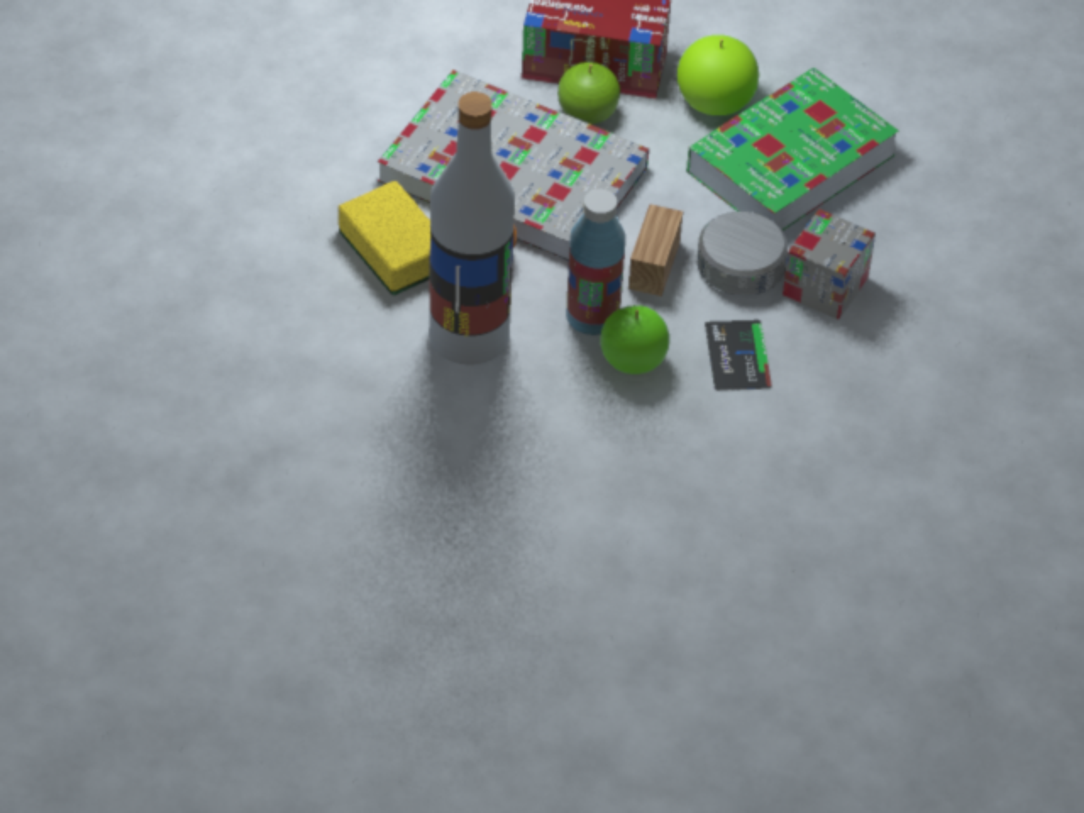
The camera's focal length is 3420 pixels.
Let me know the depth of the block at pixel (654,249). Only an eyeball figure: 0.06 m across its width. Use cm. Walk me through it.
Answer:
True size ≈ 4.0 cm
Edge pixels: (635, 243), (675, 256)
Apparent size = sqrt((675 - 635)^2 + (256 - 243)^2) = 42 px
Depth = focal length * true size / apparent size = 3420 * 4.0 / 42 = 325.7 cm
